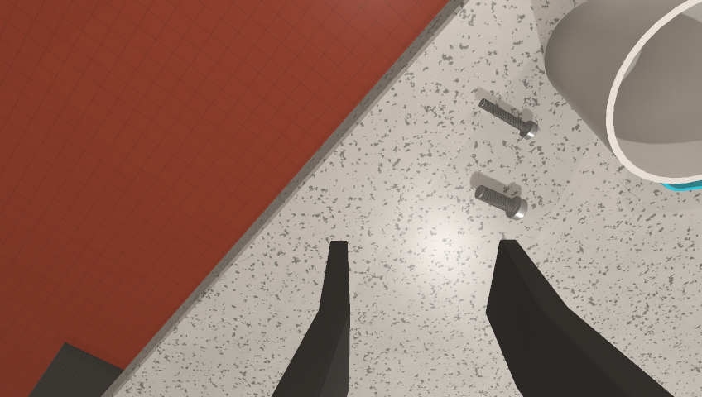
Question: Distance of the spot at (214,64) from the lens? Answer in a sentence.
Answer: It's 113.1 centimetres away.

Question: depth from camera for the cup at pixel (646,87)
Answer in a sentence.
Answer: It's roughly 26.2 centimetres from the lens.

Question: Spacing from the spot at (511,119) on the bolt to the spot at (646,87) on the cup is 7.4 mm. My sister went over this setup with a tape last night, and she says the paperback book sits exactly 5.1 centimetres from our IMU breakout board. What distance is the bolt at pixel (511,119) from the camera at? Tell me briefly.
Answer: About 28.3 centimetres.

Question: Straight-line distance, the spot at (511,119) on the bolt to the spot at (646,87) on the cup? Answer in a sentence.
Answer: It looks closer to 7.4 centimetres, so I'd double-check that 7.4 mm.

